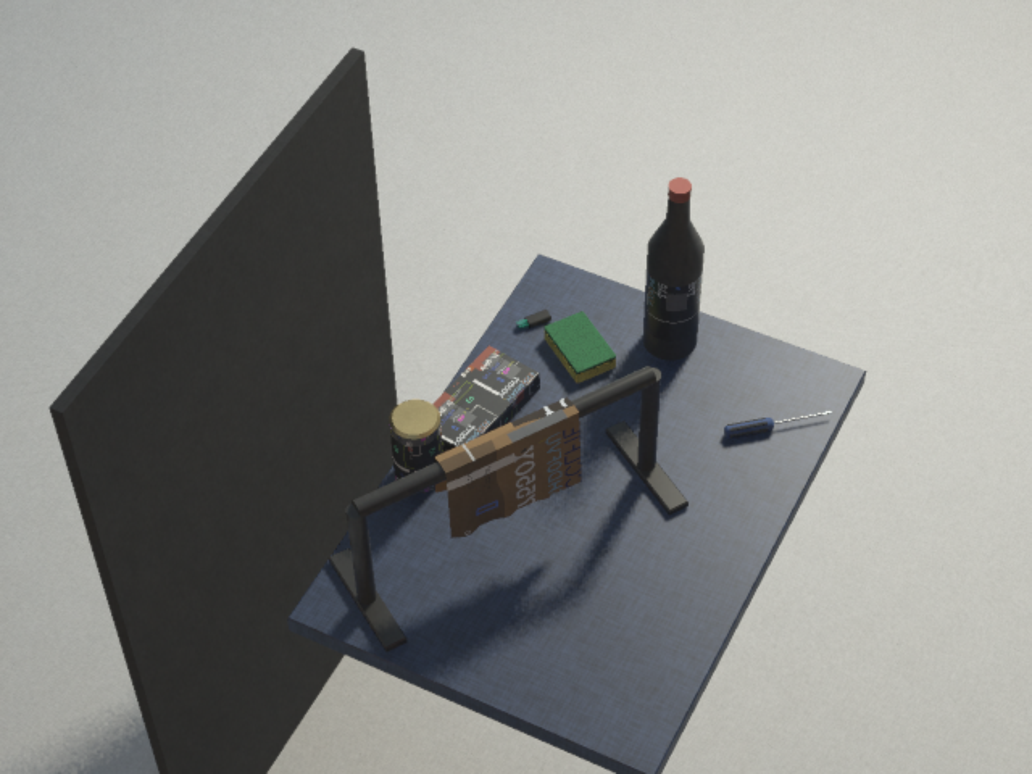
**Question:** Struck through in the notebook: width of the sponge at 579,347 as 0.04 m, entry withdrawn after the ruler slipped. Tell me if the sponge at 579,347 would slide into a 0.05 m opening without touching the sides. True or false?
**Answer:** False.

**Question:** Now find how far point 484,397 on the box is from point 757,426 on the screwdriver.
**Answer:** Measured in 3D, the distance from point 757,426 on the screwdriver to point 484,397 on the box is 0.37 m.

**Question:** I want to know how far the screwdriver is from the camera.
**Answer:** The depth of the screwdriver is 2.72 m.

